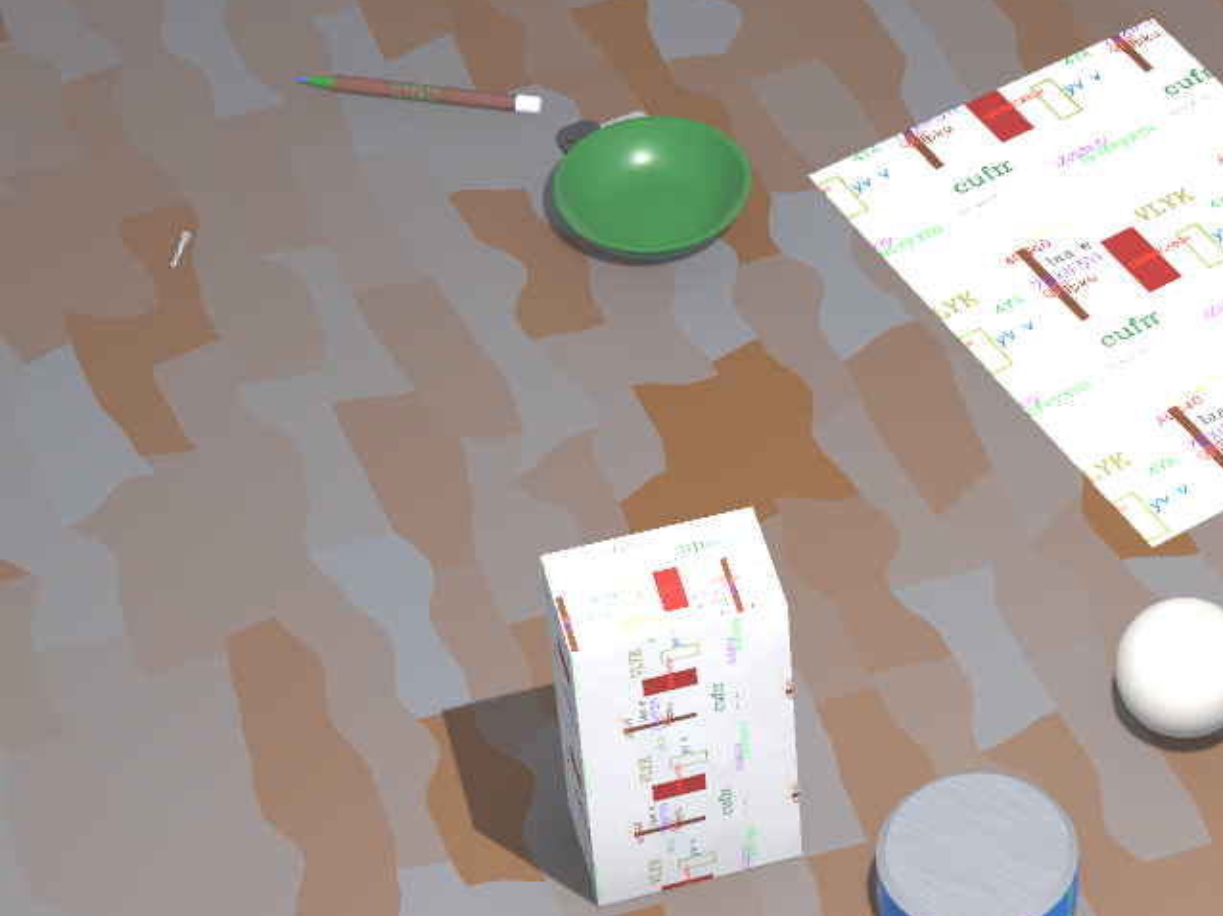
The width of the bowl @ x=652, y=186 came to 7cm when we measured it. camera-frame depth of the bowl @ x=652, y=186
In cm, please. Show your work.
Real span ≈ 7.0 cm (your figure)
Edges: (554, 186), (750, 186)
Apparent span = 750 - 554 = 196 px
Focal length ≈ 4390 px
Distance = focal length · real span / apparent span = 4390 · 7.0 / 196 = 156.8 cm
